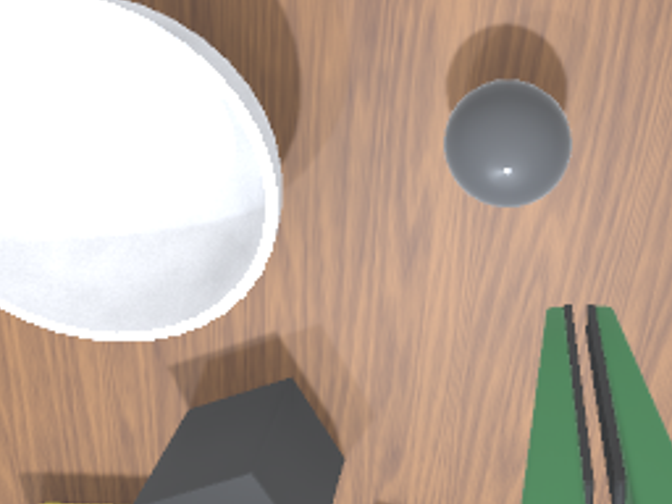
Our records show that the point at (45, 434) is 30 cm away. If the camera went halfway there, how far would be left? 15 cm
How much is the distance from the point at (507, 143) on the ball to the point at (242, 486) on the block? Around 13.3 cm
